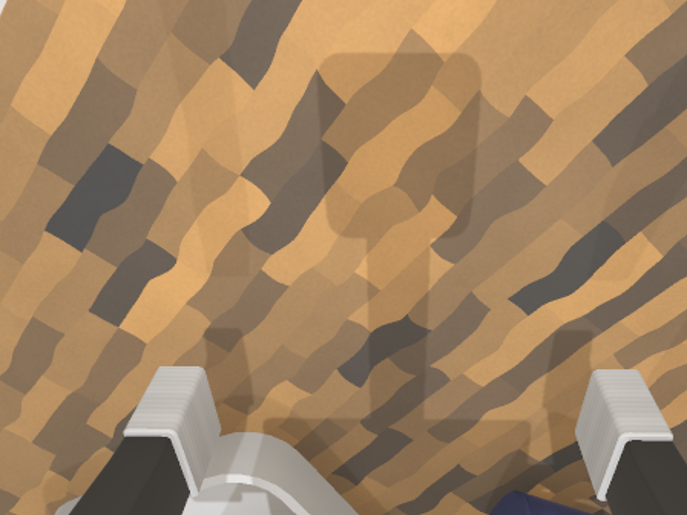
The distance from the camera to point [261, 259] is 5 inches.
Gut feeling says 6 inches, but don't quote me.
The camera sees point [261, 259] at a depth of 5 inches.
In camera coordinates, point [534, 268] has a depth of 5 inches.
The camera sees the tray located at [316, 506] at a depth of 6 inches.
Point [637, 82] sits 4 inches from the camera.
